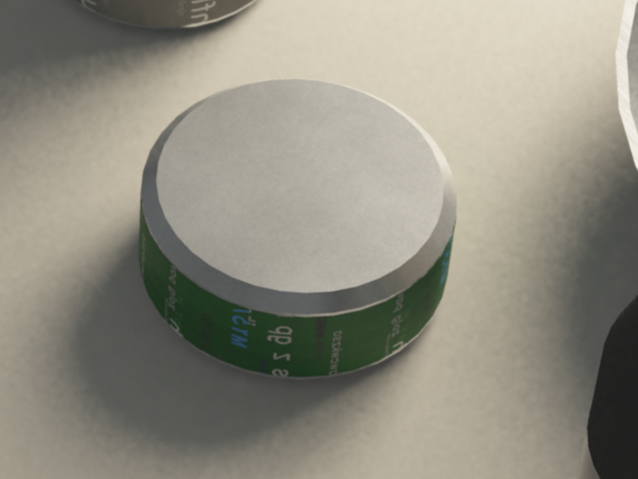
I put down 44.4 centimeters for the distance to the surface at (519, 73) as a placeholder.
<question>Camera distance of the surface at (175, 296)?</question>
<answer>84.5 centimeters</answer>
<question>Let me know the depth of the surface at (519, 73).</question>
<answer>93.4 centimeters</answer>
